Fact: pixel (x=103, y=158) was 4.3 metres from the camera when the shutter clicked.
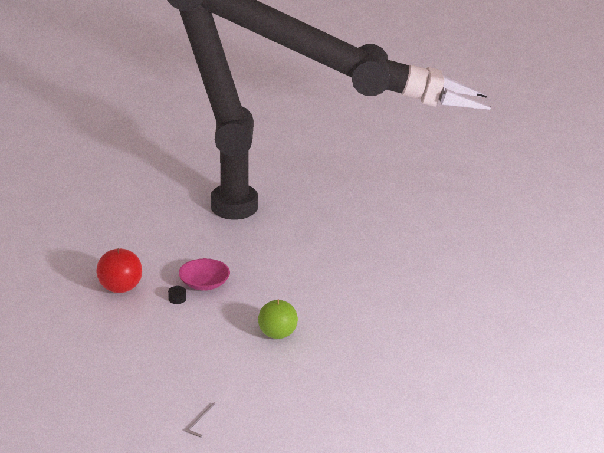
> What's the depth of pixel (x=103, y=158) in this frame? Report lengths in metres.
4.3 metres, going by the figure you gave.
